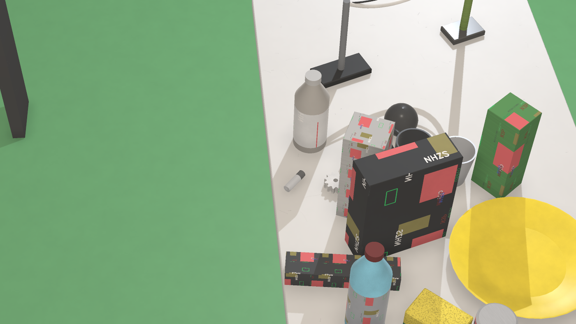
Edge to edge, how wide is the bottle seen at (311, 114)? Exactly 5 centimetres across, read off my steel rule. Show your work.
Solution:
Actual span = 5.0 cm (from the question)
There's nothing to calculate: the width is 5.0 cm.
